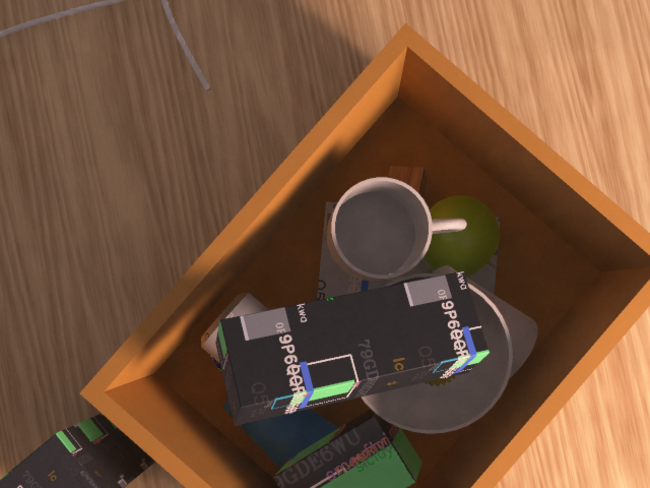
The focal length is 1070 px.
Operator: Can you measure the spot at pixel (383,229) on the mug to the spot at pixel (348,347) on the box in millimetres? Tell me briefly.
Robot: They're about 195 mm apart.
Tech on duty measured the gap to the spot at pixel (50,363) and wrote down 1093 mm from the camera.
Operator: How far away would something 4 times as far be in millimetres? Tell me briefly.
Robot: It works out to 4372 mm.
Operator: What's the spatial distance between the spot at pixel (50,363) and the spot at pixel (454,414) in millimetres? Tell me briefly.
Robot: I get 422 mm.
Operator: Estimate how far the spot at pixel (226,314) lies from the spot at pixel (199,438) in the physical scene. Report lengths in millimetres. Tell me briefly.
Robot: 116 mm
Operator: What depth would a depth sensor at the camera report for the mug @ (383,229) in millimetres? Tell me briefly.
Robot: Depth: 1002 mm.
